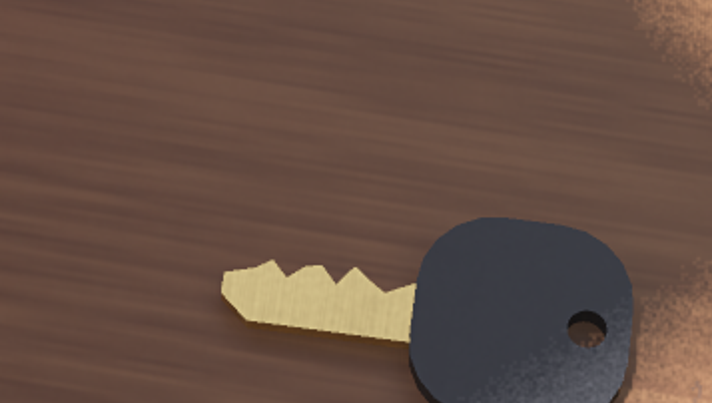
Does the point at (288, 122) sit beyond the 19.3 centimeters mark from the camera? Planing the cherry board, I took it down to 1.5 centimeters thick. yes
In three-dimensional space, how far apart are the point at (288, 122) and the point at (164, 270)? about 2.1 centimeters
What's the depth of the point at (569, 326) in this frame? about 28.7 centimeters
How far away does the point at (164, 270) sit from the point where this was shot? about 29 centimeters
